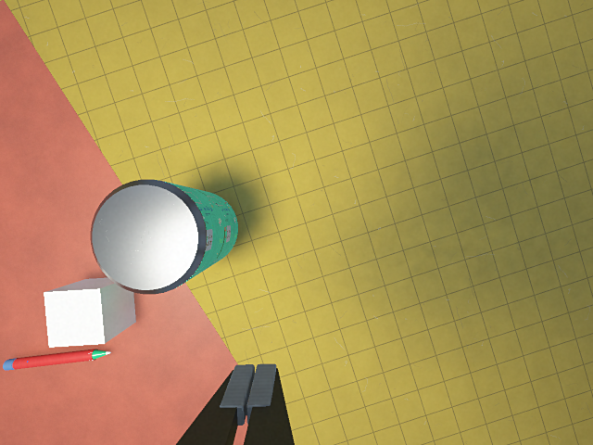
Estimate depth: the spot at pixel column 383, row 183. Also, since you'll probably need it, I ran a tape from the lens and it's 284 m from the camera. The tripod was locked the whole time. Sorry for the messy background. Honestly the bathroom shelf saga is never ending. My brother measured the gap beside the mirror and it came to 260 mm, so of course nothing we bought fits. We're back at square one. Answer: I think there's been a mix-up: it looks like 284 mm, not 284 m.
